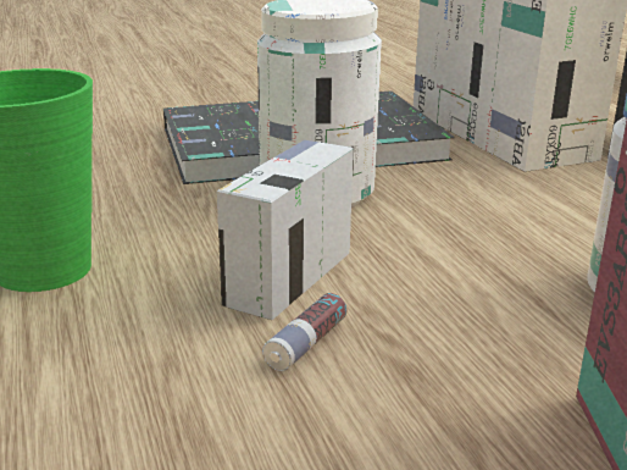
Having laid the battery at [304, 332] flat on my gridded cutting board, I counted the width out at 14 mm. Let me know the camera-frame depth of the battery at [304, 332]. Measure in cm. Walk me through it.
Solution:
True span ~ 1.4 cm (from the question)
Edge pixels: (294, 318), (315, 343)
Apparent span = sqrt((315 - 294)**2 + (343 - 318)**2) = 33 px
Focal length ~ 840 px
Depth = focal length * true span / apparent span = 840 * 1.4 / 33 = 35.6 cm
